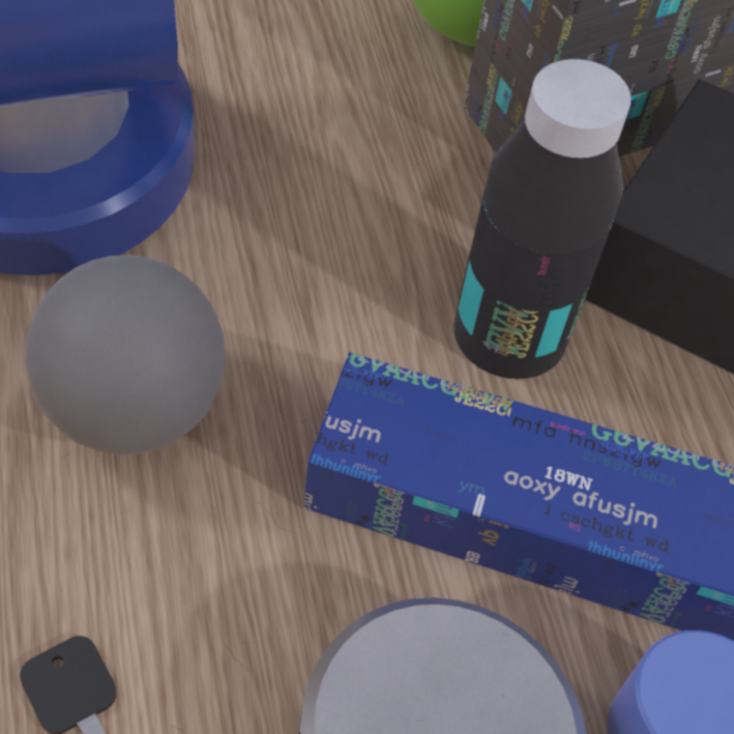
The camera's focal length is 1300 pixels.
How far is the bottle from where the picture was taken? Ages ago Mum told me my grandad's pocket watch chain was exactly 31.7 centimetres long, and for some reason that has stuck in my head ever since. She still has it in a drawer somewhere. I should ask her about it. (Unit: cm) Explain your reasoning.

True size ≈ 4.3 cm
Endpoints: (483, 196), (605, 240)
Size in pixels = √((605 − 483)² + (240 − 196)²) = 130 px
Distance from the camera = focal length × true size / size in pixels = 1300 × 4.3 / 130 = 43.0 cm
